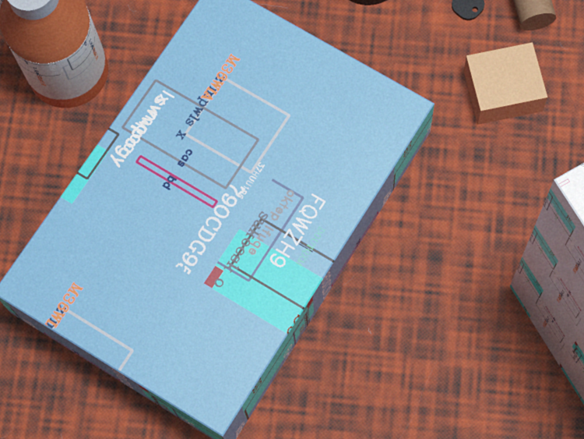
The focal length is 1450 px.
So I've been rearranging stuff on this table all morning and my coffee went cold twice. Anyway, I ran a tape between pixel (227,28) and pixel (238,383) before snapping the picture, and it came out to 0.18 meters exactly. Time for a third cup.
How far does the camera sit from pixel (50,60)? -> That's 0.71 meters.
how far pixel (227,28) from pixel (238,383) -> Using the given value, 0.18 meters.
